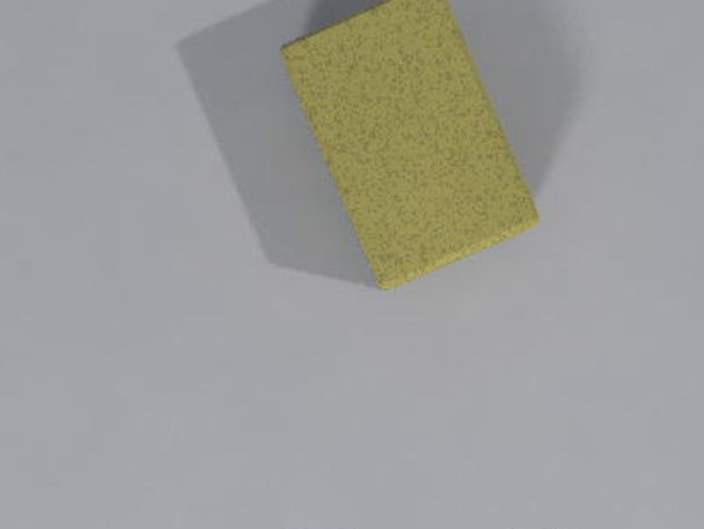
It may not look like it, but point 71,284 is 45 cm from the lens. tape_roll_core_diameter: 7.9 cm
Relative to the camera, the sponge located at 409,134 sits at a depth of 40.5 cm.
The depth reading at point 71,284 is 45 cm.
